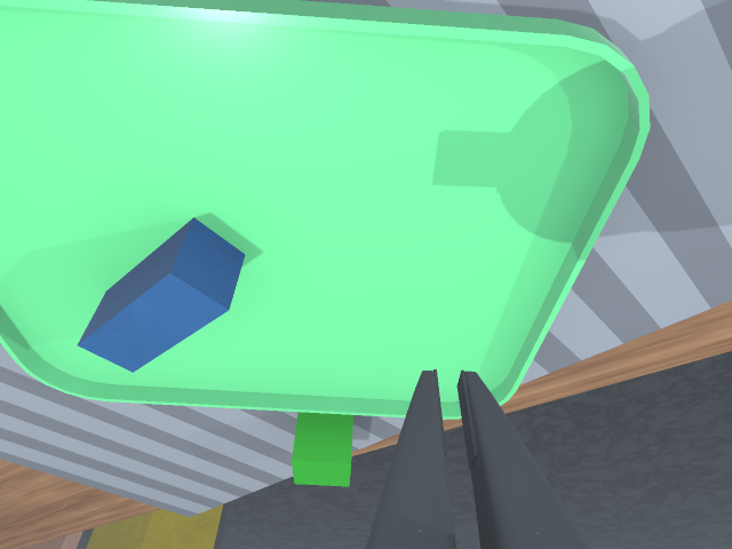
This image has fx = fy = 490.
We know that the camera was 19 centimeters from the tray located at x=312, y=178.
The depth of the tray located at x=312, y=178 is 19 centimeters.
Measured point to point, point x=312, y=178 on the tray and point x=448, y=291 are 9 centimeters apart.
